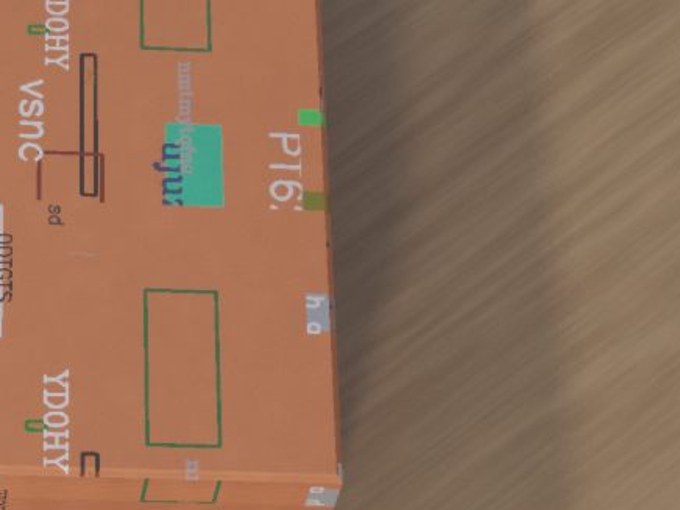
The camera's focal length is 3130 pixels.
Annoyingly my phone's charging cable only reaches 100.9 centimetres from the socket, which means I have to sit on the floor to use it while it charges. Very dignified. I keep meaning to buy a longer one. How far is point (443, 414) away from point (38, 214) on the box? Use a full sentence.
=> Going straight from point (38, 214) on the box to point (443, 414) covers 6.1 centimetres.
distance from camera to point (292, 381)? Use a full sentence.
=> The range from the camera to point (292, 381) is 37 centimetres.
